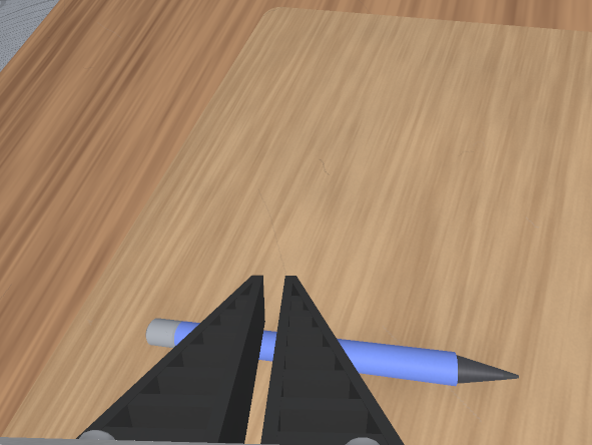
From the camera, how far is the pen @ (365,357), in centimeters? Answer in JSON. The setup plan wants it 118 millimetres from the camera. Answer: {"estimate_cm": 12.1}
